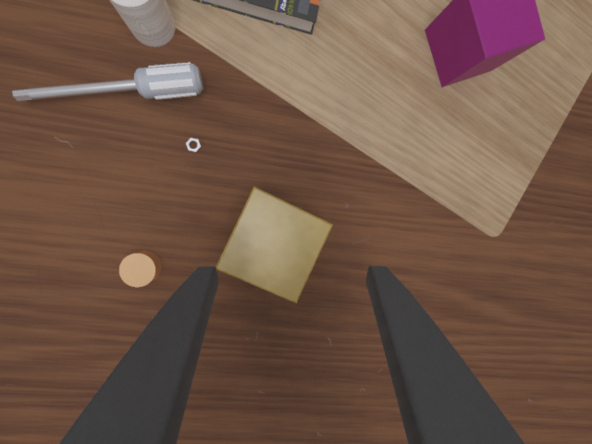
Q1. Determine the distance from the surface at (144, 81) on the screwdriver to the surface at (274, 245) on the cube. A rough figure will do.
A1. 15 centimeters

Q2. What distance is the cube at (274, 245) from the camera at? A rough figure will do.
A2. 18 centimeters

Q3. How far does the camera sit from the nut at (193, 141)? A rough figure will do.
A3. 22 centimeters

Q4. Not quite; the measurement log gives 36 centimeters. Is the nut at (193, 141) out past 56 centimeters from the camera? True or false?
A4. False

